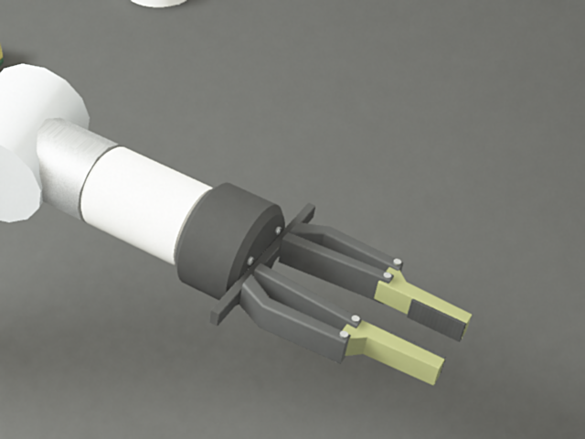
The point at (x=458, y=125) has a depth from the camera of 110.2 cm.
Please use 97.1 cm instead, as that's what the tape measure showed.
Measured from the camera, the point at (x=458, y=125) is 97.1 cm away.
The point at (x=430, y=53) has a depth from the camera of 104.9 cm.
